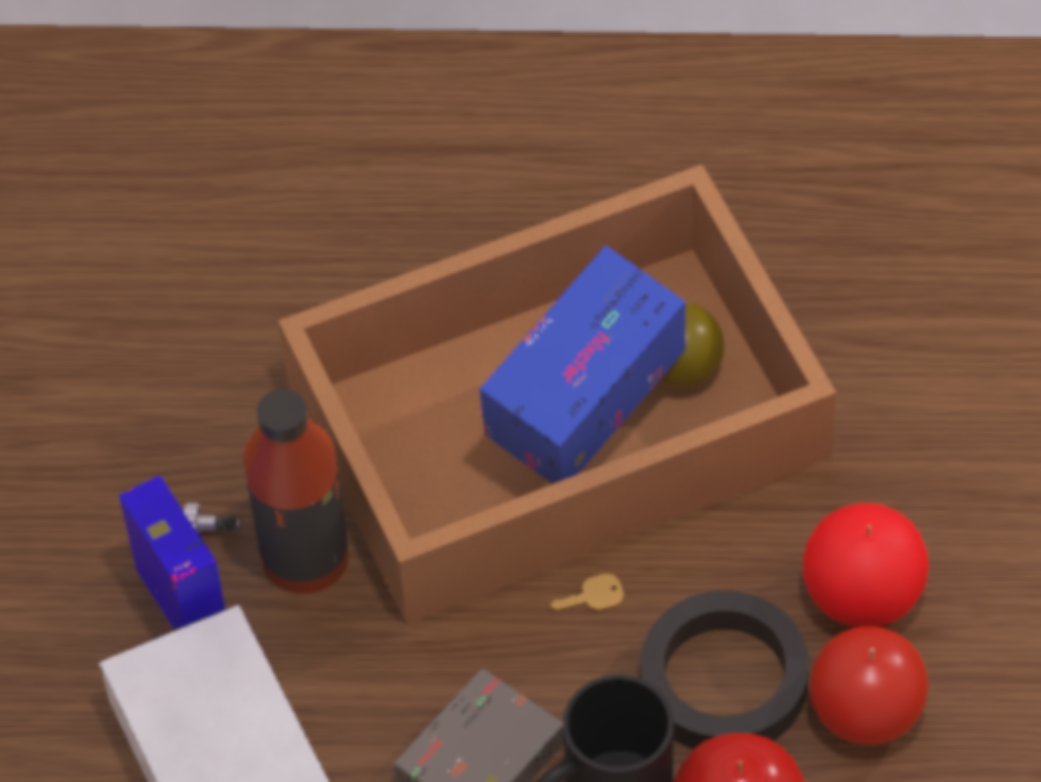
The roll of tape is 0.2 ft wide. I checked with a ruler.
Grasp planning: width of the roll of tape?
0.2 ft
